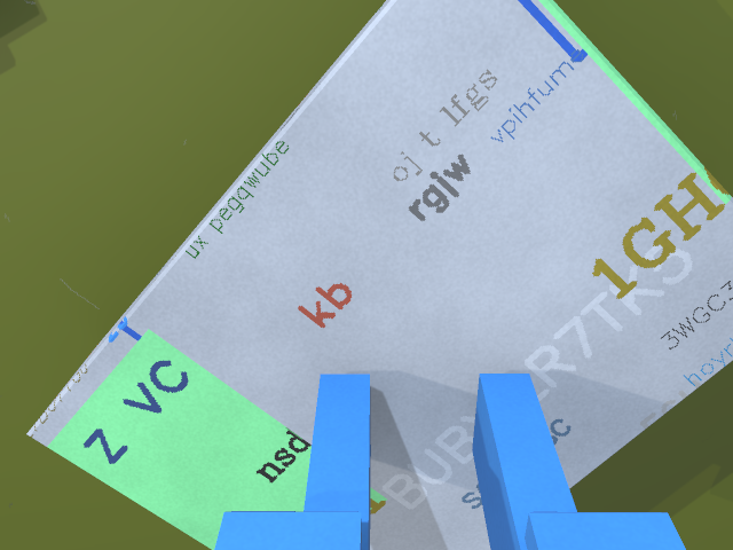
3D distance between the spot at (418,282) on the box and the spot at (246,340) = 0.038 metres
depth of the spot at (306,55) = 0.152 metres
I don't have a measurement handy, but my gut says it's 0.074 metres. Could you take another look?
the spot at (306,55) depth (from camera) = 0.152 metres
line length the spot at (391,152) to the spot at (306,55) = 0.05 metres
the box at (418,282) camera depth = 0.128 metres
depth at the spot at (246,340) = 0.132 metres
